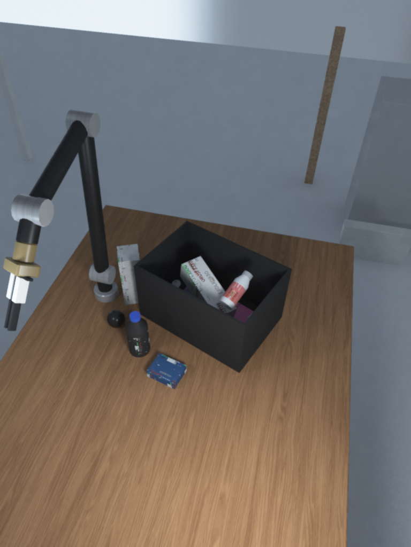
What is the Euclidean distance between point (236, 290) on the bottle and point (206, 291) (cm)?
9.9 cm.
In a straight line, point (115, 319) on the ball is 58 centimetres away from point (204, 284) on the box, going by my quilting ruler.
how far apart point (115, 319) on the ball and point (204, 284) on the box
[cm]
58 cm.
